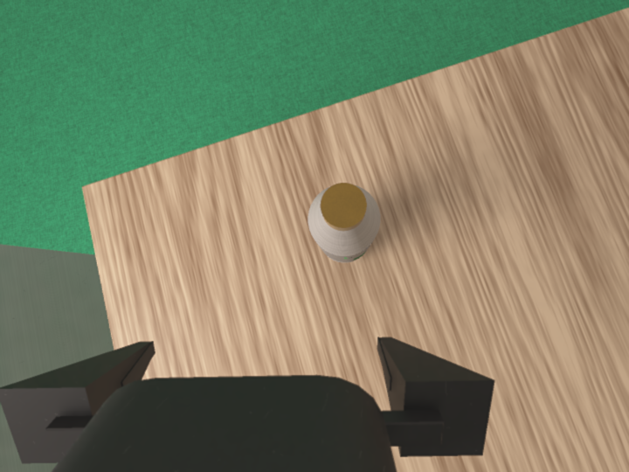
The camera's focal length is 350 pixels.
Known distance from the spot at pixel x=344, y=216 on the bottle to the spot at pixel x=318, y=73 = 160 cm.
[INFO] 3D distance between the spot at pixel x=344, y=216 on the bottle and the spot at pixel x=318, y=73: 160 cm
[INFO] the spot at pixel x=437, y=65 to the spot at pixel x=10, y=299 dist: 178.6 cm
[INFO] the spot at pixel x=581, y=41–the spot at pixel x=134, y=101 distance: 185.8 cm
